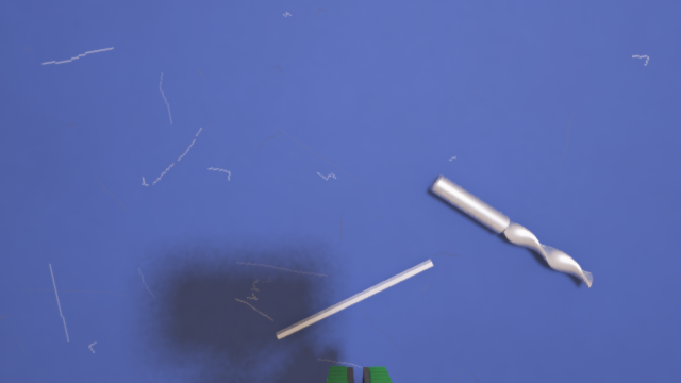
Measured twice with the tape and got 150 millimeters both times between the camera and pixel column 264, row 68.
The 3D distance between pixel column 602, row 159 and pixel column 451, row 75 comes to 60 millimeters.
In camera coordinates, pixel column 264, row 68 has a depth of 150 millimeters.
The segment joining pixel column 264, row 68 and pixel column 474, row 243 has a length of 97 millimeters.
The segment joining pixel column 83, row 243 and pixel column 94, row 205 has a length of 15 millimeters.
